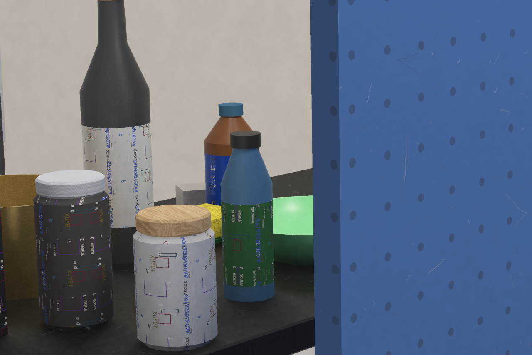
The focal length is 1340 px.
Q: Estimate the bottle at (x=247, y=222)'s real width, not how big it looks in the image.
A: 0.05 meters
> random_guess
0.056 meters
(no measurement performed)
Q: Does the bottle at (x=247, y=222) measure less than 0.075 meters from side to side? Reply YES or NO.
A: YES
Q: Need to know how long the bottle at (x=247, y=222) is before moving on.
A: 0.167 meters
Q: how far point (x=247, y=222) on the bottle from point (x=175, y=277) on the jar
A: 0.163 meters
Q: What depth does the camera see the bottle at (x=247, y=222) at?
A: 1.29 meters
